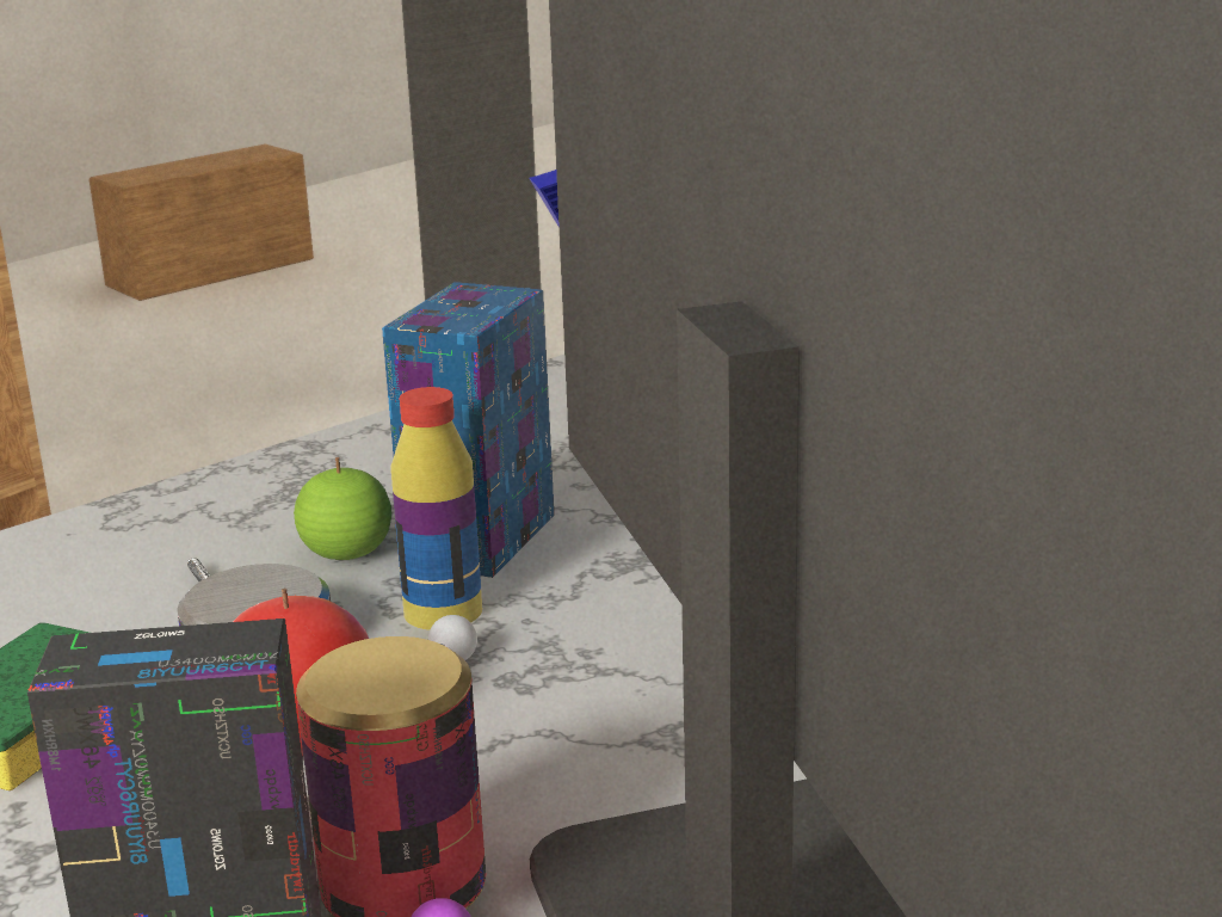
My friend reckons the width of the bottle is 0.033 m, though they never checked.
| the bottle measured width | 0.045 m |
